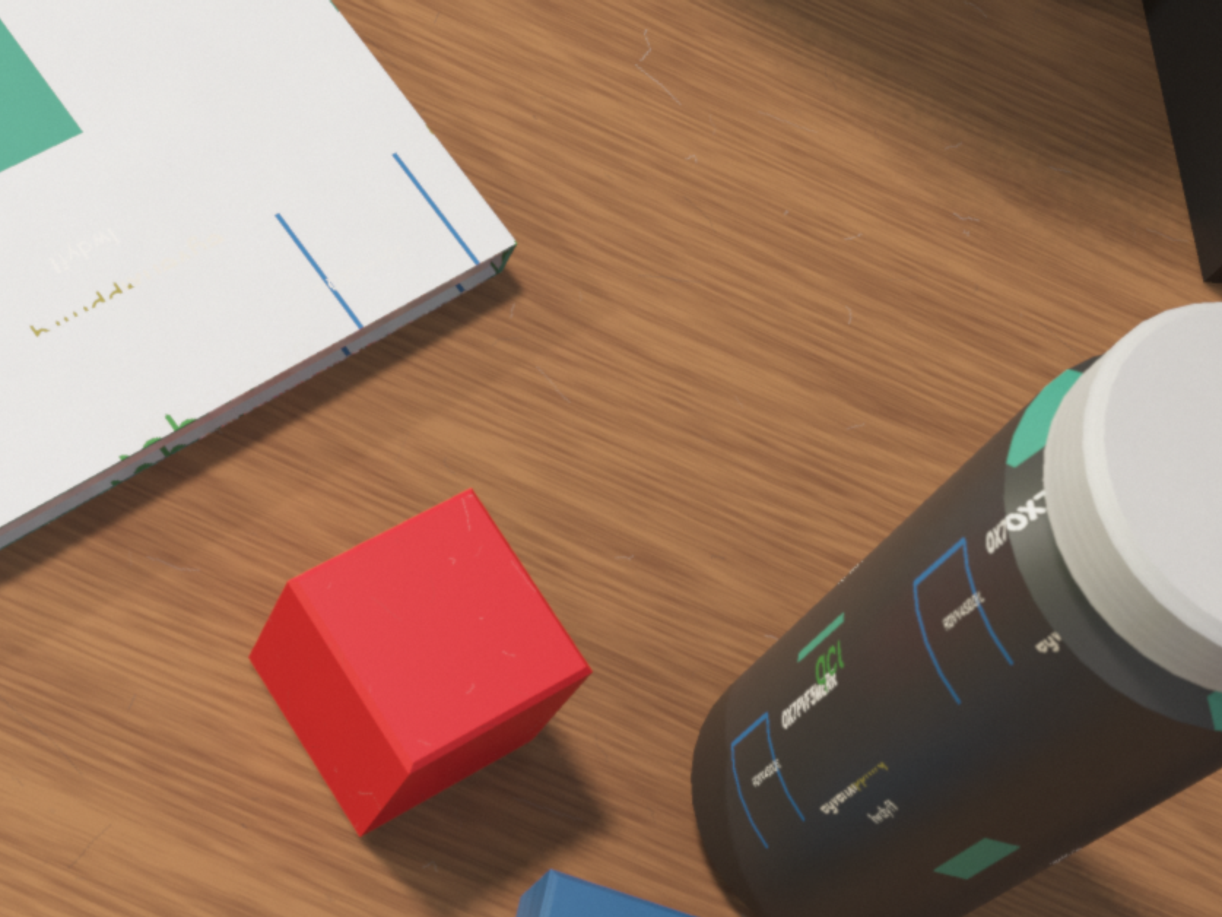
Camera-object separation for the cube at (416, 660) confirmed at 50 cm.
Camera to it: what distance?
50 cm

